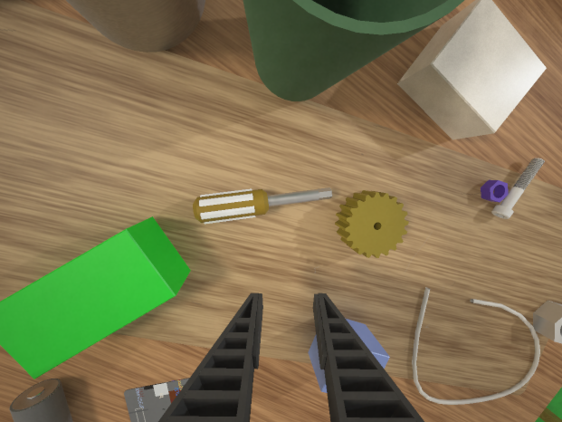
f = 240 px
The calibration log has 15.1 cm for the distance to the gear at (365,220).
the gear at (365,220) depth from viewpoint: 15.1 cm.
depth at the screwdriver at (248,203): 14.2 cm.
